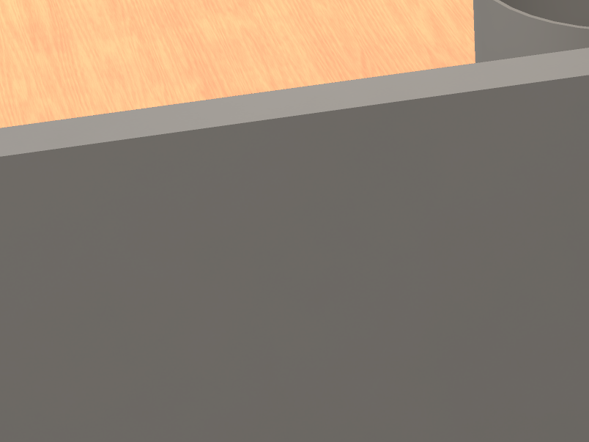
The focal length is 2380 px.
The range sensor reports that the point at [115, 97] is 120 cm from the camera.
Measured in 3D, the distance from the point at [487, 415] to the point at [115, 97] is 63 cm.
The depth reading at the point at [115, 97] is 120 cm.
